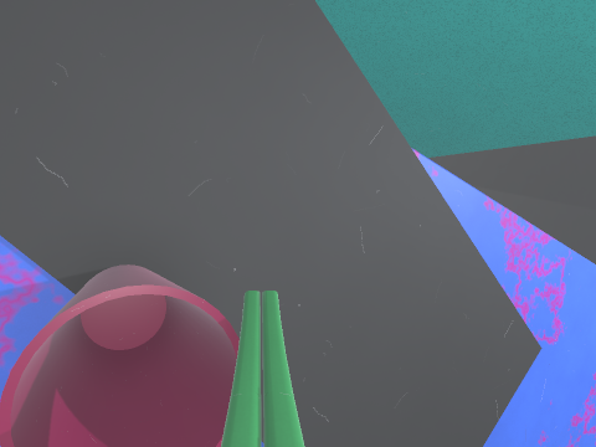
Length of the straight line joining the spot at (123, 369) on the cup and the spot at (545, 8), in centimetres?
Just about 66.5 cm.

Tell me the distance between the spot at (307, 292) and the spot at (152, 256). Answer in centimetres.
Somewhere around 11.3 cm.

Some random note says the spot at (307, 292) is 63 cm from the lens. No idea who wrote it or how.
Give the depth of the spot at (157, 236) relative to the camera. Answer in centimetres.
It's 20.5 cm away.

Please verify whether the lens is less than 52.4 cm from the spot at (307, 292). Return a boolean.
True

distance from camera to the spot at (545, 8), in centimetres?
Somewhere near 52.4 cm.

